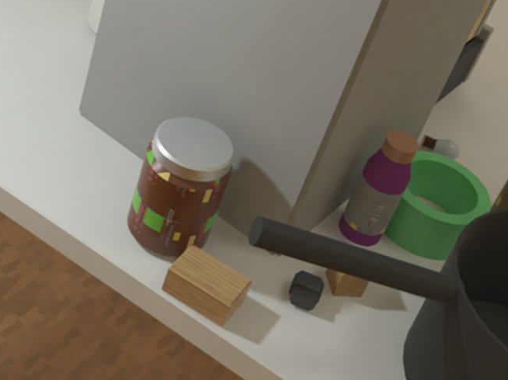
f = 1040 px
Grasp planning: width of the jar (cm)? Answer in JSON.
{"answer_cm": 7}
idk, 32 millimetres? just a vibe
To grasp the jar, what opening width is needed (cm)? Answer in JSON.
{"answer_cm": 7}
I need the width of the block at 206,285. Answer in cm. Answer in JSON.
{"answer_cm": 4.4}
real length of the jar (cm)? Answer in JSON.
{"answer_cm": 11.8}
